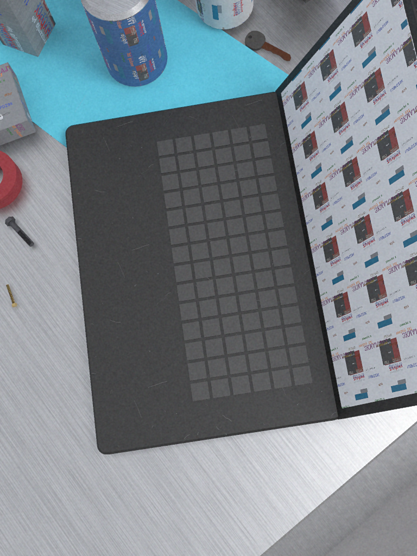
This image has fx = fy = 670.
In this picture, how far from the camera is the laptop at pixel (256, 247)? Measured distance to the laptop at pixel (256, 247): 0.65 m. 0.65 m
